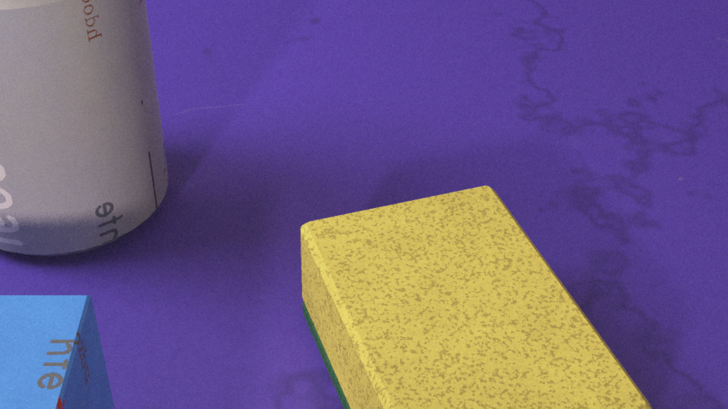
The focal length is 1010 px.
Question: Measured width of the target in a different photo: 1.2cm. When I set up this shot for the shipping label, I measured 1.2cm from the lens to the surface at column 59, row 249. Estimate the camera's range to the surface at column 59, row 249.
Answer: About 35.4cm, going by the photo. Is 1.2cm a typo?

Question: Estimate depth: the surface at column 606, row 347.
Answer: approximately 27.9cm

